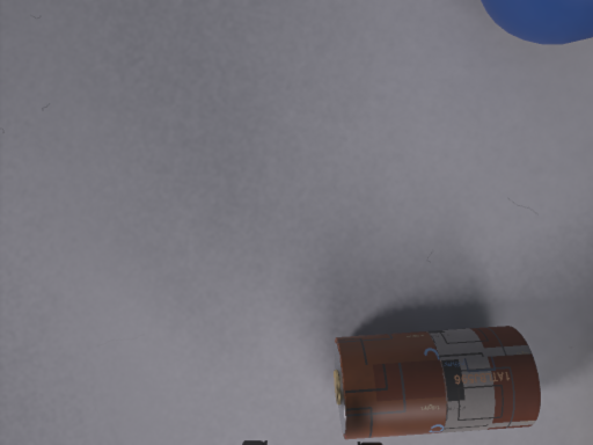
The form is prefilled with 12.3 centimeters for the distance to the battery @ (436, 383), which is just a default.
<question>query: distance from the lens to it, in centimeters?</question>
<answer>15 centimeters.</answer>
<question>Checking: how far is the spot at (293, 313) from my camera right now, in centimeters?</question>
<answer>18.2 centimeters.</answer>
